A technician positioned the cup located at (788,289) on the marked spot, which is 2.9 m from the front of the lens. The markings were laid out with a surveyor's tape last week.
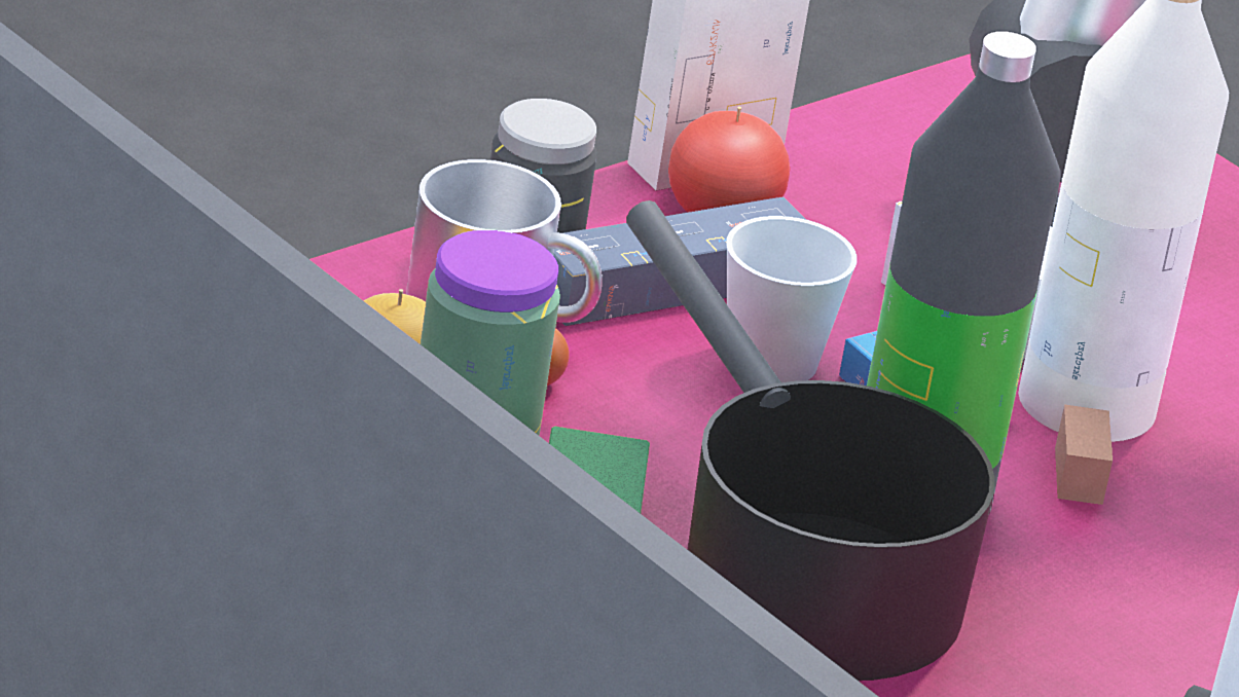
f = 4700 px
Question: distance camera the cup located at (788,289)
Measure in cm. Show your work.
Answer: Distance = 290.0 cm (from the question)
No estimate is needed, so the answer is 290.0 cm.
